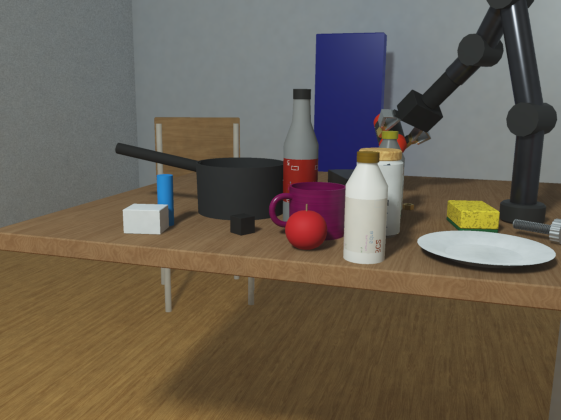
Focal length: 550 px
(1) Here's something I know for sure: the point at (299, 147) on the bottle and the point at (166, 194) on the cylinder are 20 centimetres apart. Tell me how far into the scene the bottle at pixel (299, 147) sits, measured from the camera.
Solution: 77.4 centimetres
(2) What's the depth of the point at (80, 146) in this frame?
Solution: 331.2 centimetres
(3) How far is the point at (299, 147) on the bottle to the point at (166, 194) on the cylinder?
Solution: 20 centimetres
